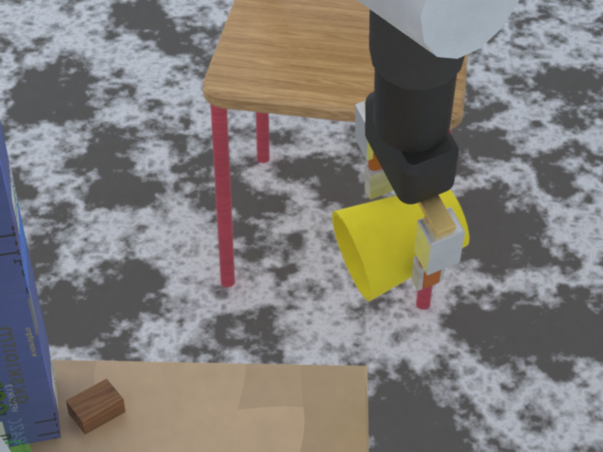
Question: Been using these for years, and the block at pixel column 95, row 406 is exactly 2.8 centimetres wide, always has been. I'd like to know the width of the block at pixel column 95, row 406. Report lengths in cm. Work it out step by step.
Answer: Physical size = 2.8 cm (your figure)
Answer: 2.8 cm
